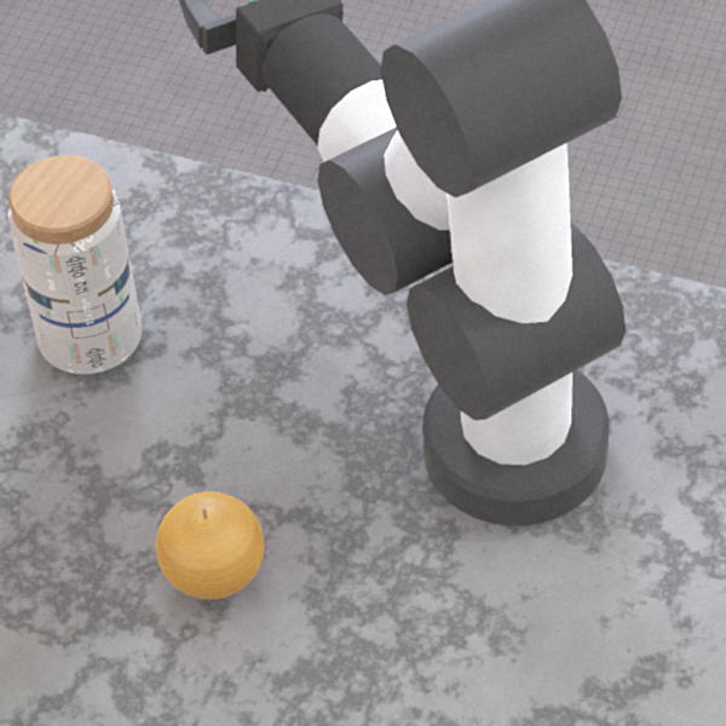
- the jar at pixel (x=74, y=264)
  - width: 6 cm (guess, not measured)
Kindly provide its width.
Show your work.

Depth ≈ 162.3 cm
Edges: (21, 277), (127, 252)
Size in the image = √((127 − 21)² + (277 − 252)²) = 109 px
Focal length ≈ 2560 px
True size = depth × size in the image ÷ focal length = 162.3 × 109 ÷ 2560 = 6.9 cm
